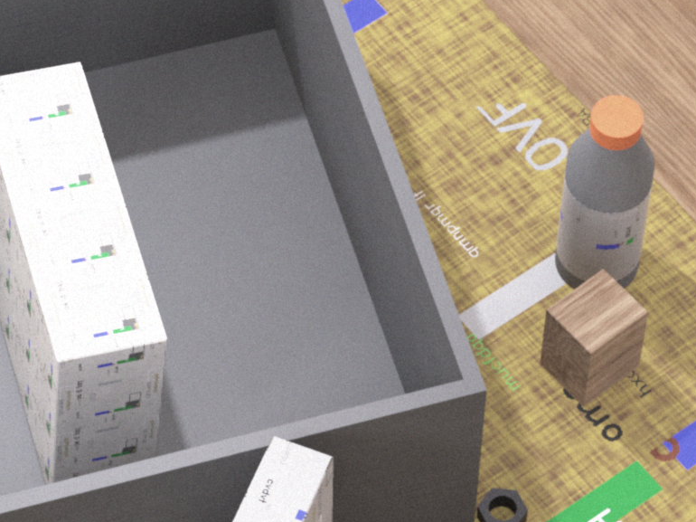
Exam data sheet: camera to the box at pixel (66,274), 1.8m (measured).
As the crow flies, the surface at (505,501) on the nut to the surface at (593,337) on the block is 0.1m.
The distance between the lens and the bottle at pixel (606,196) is 1.9m.
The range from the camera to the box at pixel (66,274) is 1.8m.
